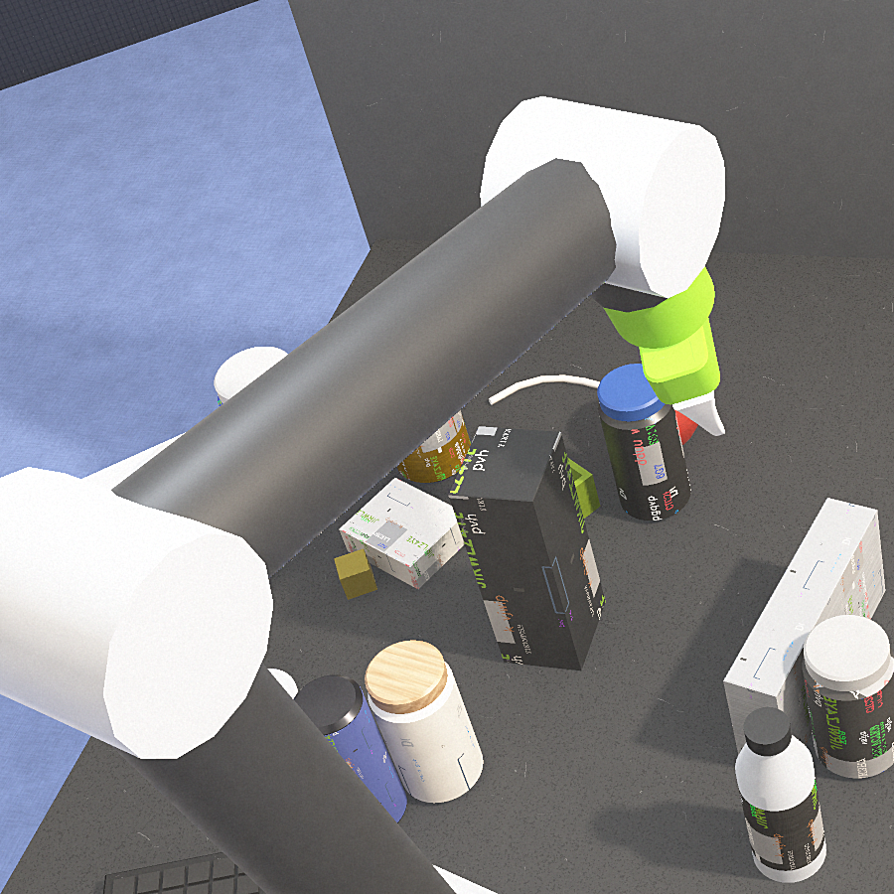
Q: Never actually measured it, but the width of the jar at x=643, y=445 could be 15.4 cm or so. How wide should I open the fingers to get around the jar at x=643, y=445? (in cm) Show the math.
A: Distance from the camera ≈ 146.5 cm
Edges: (608, 450), (679, 434)
Size in pixels = √((679 − 608)² + (450 − 434)²) = 73 px
Focal length ≈ 1800 px
Actual size = distance from the camera × size in pixels ÷ focal length = 146.5 × 73 ÷ 1800 = 5.9 cm
